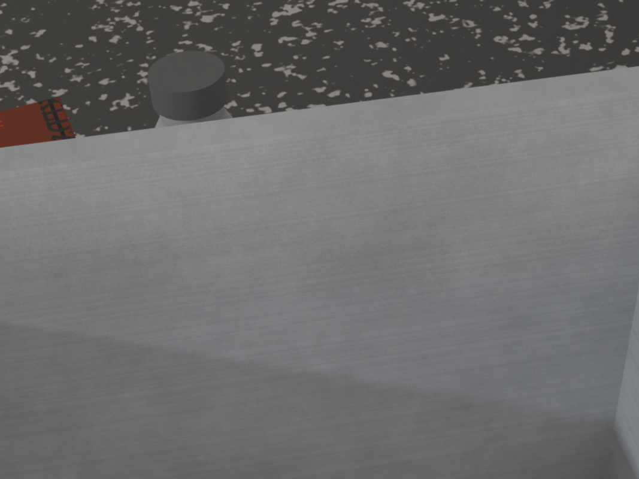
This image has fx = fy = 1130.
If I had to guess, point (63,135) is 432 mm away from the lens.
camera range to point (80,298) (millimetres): 393
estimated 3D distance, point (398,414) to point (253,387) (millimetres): 63
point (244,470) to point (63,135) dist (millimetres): 162
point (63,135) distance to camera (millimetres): 485
